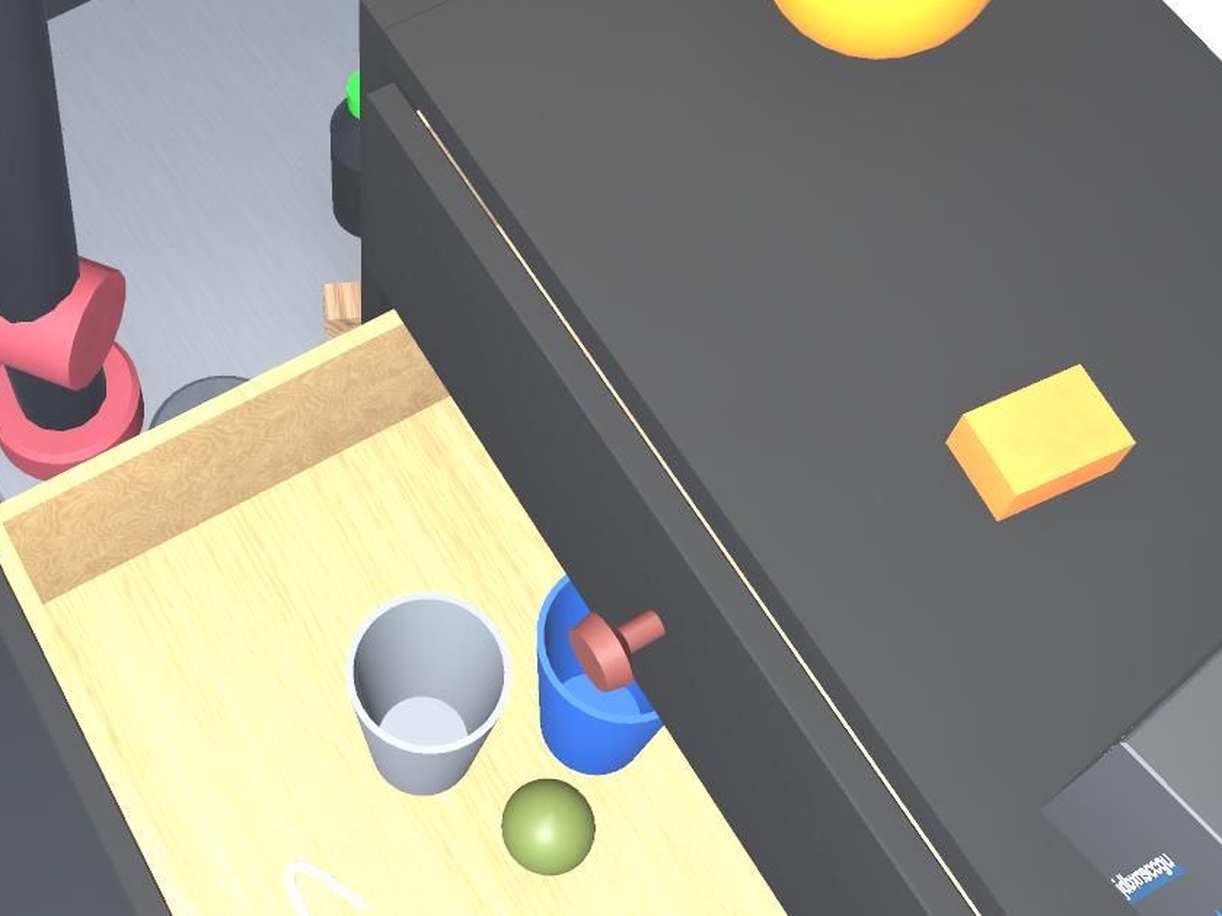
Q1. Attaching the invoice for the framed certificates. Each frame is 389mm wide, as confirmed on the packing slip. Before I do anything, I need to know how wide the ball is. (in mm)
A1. approx. 39mm

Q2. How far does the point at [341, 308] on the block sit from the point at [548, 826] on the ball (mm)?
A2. approx. 401mm

